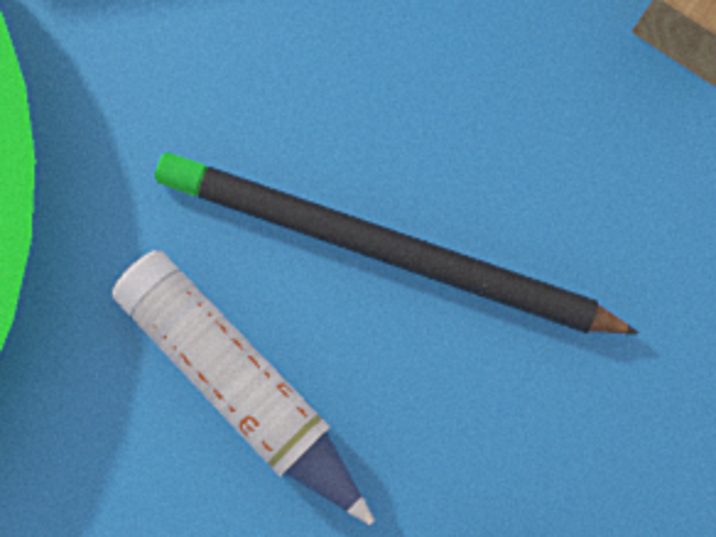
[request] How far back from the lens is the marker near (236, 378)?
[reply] ~0.304 m
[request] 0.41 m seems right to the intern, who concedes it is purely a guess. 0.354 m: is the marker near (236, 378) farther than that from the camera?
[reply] no
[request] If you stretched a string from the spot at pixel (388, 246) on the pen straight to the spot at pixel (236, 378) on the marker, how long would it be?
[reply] ~0.054 m
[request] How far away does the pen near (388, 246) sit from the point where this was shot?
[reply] ~0.321 m
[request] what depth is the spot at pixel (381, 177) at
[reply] ~0.334 m
